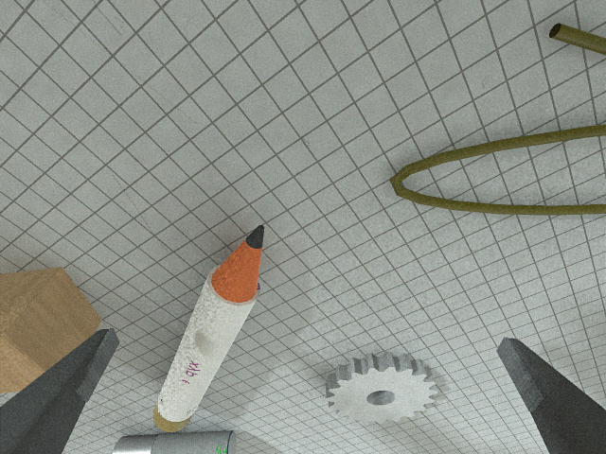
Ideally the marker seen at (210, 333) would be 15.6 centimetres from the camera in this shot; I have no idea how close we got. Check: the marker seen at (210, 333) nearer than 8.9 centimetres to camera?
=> no
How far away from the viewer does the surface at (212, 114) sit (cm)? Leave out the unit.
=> 8.9
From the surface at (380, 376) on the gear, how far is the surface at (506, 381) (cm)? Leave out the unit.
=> 6.8
